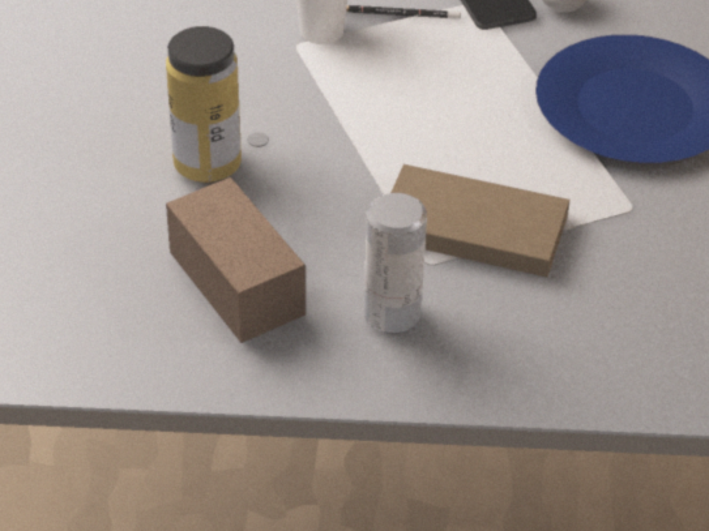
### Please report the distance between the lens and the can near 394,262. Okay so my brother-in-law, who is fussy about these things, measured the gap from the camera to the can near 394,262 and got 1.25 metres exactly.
The camera sees the can near 394,262 at a depth of 1.25 metres.

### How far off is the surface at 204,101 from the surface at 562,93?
The surface at 562,93 and the surface at 204,101 are 0.32 metres apart.

